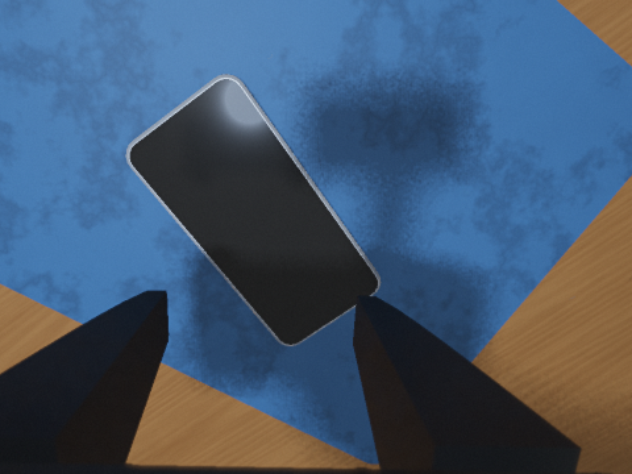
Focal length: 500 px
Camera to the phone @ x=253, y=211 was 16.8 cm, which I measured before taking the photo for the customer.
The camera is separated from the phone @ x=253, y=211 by 16.8 cm.
